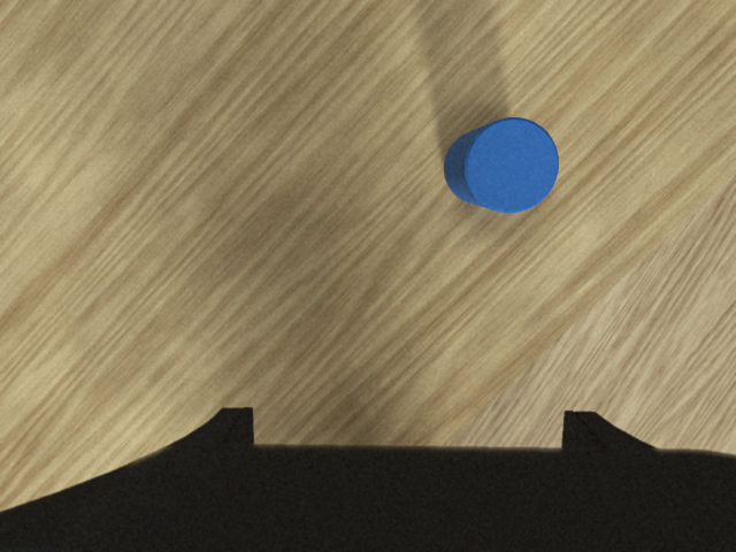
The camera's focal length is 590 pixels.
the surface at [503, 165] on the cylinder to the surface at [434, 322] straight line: 92 mm.
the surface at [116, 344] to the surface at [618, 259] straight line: 227 mm.
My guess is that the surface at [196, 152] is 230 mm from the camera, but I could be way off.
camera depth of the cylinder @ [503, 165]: 195 mm.
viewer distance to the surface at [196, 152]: 253 mm.
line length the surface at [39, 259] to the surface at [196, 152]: 85 mm.
